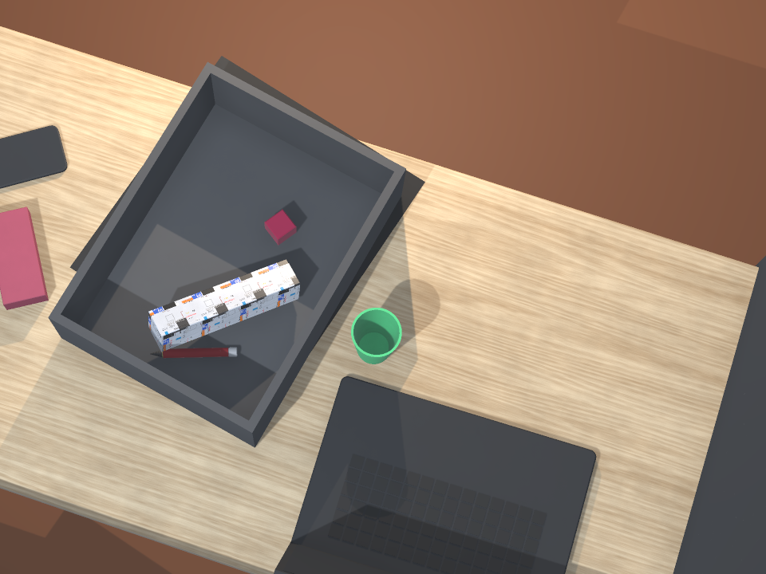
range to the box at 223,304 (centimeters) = 222
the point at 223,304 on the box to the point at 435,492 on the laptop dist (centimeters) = 37
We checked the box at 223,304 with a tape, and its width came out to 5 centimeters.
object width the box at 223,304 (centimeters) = 5
